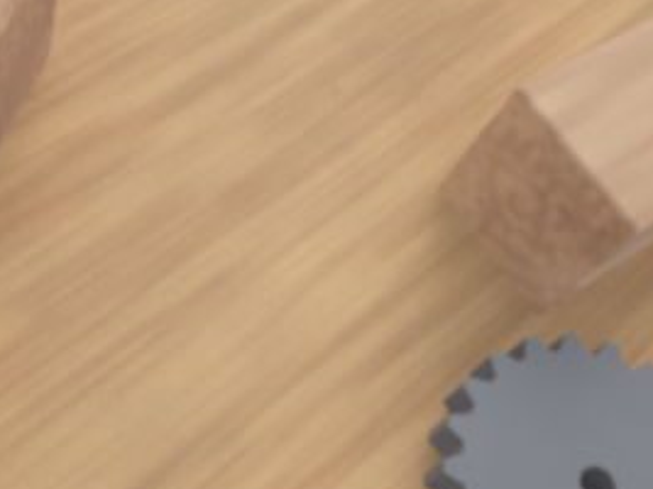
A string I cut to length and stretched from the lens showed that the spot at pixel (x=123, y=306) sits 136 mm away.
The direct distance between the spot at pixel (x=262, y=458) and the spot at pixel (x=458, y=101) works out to 69 mm.
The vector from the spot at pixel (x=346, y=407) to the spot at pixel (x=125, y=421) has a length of 29 mm.
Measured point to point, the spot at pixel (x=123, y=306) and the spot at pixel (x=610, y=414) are 66 mm apart.
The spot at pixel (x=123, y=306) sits 136 mm from the camera.
